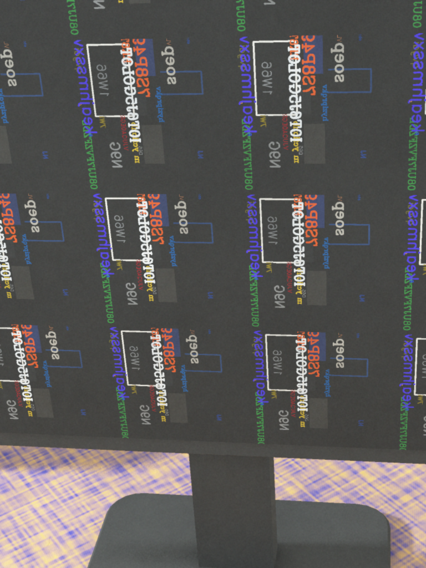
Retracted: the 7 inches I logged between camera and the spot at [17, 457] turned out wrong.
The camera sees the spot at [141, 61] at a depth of 22 inches.
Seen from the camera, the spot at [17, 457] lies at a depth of 35 inches.
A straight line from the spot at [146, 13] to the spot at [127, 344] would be 8 inches long.
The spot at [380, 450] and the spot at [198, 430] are 5 inches apart.
